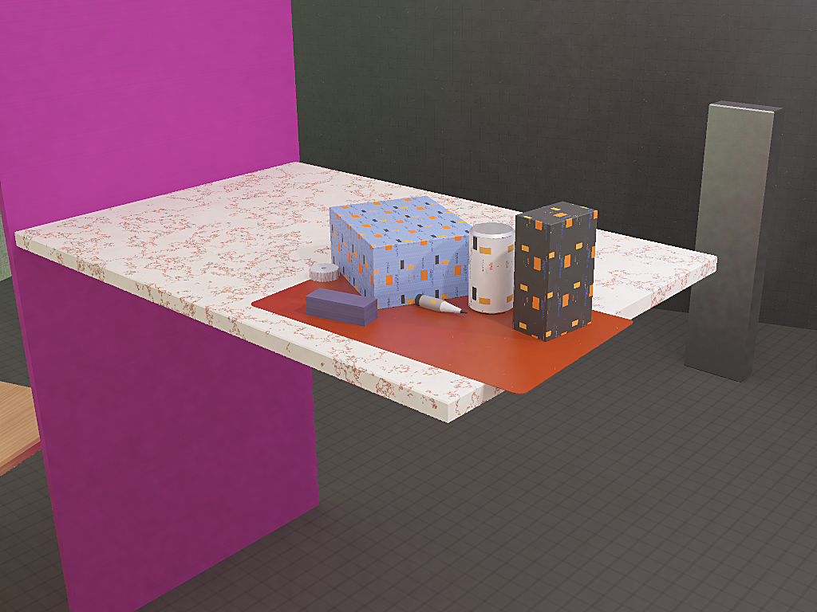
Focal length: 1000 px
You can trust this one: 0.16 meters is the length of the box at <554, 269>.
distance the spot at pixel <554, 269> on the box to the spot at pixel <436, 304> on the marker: 0.18 meters
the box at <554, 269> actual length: 0.16 meters
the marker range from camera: 1.26 meters
